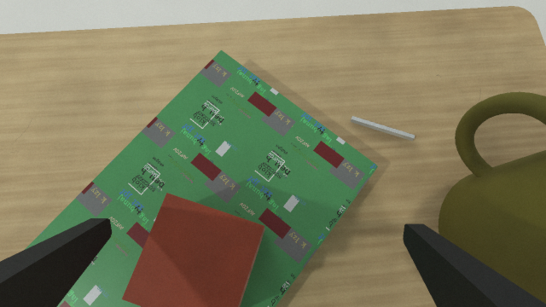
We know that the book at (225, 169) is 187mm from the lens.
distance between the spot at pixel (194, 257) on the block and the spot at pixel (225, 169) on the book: 66mm
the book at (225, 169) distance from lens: 187mm
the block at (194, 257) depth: 130mm
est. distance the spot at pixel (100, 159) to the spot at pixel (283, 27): 165mm
